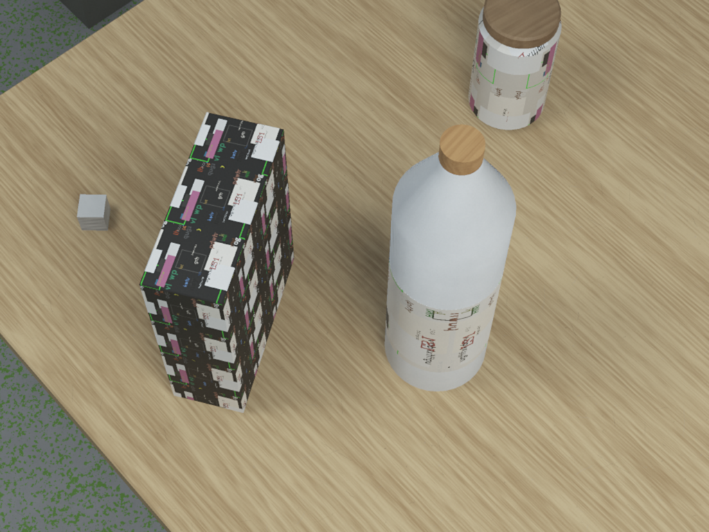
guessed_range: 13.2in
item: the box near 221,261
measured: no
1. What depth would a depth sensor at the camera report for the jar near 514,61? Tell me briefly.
Estimated at 44.2in.
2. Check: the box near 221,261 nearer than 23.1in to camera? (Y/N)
N
